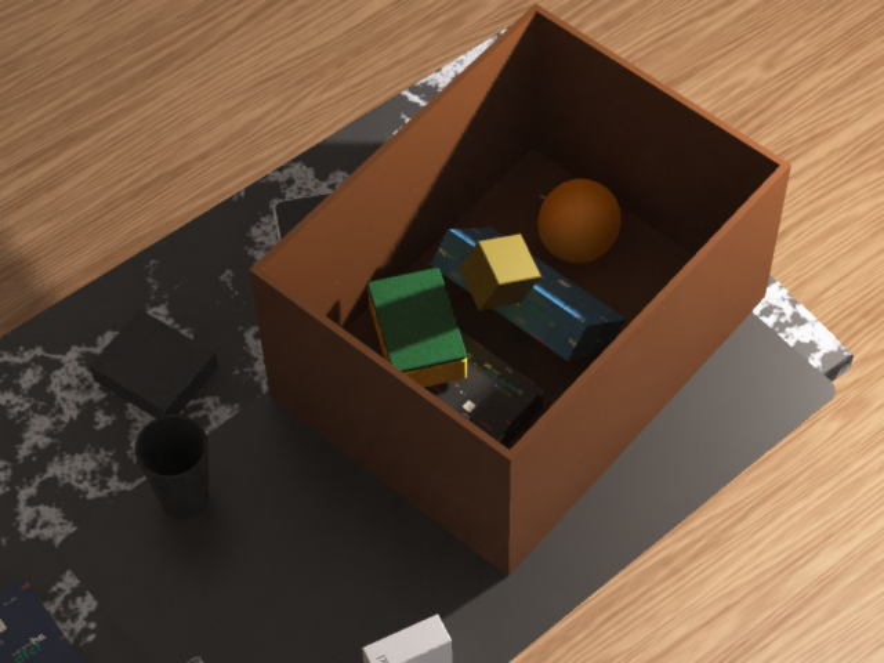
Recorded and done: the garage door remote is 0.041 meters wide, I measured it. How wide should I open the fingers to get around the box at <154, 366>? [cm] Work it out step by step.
Distance from the camera ≈ 211.4 cm
Endpoints: (112, 341), (196, 392)
Span in pixels = √((196 − 112)² + (392 − 341)²) = 98 px
Focal length ≈ 2180 px
Real span = distance from the camera × span in pixels ÷ focal length = 211.4 × 98 ÷ 2180 = 9.5 cm
